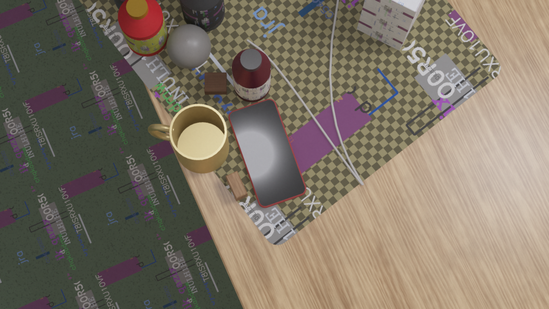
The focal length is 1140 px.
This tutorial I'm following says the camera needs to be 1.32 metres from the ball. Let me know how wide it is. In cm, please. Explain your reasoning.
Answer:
Distance from the camera ≈ 168.2 cm
Edges: (166, 46), (210, 46)
Span in the image = 210 − 166 = 44 px
Physical span = distance from the camera × span in the image / focal length = 168.2 × 44 / 1140 = 6.5 cm
